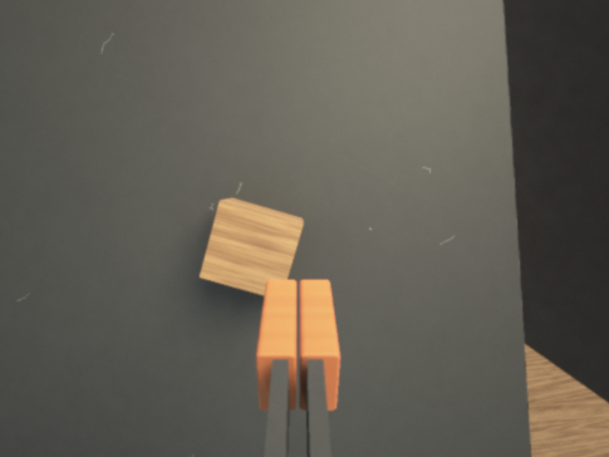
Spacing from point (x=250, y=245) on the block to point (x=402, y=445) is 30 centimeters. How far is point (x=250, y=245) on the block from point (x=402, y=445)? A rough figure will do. 30 centimeters
